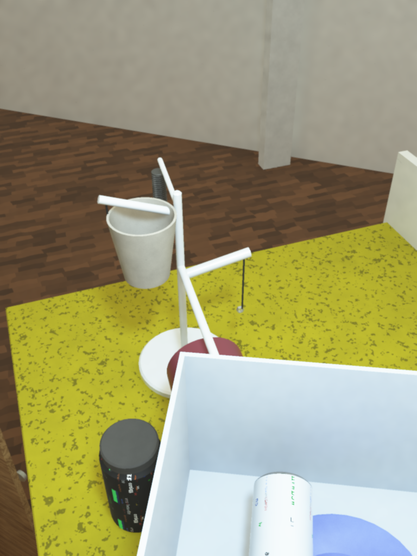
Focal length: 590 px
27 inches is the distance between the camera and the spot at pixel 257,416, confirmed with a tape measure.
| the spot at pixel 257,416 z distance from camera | 27 inches. |
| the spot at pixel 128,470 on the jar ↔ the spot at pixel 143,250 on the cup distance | 9.7 inches. |
